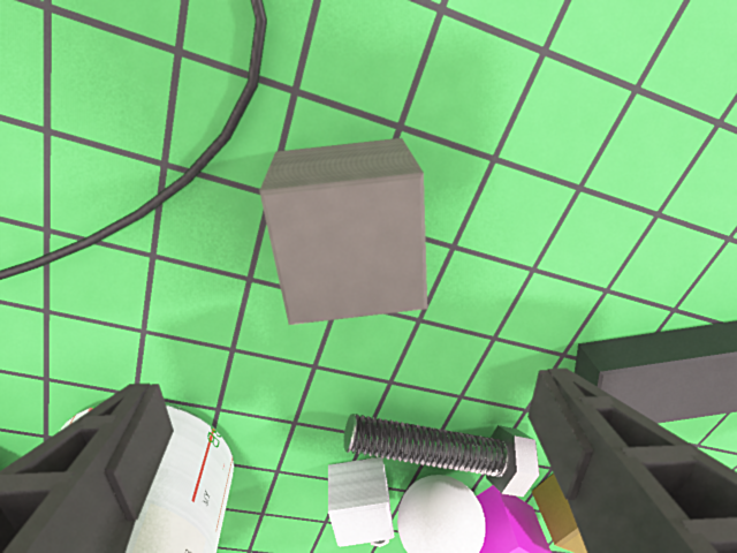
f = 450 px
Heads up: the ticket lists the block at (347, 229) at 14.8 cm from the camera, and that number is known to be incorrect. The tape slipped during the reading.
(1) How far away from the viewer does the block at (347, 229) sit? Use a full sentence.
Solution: The distance between the lens and the block at (347, 229) is 11.3 cm.
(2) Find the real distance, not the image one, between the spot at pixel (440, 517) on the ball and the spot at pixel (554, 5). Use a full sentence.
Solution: The straight-line distance between the spot at pixel (440, 517) on the ball and the spot at pixel (554, 5) is 19.2 cm.
